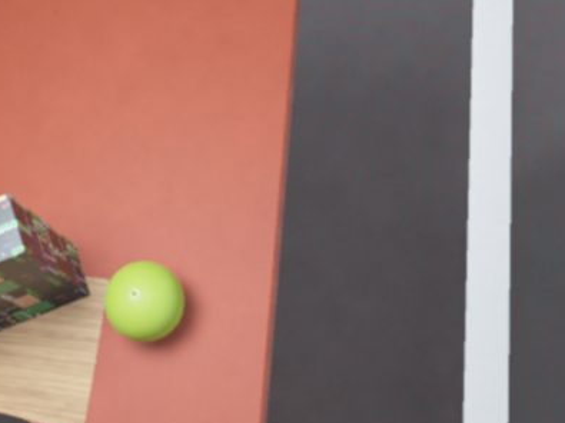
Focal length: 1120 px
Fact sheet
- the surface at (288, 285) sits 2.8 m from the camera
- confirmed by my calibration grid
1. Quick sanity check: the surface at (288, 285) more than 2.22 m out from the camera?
yes
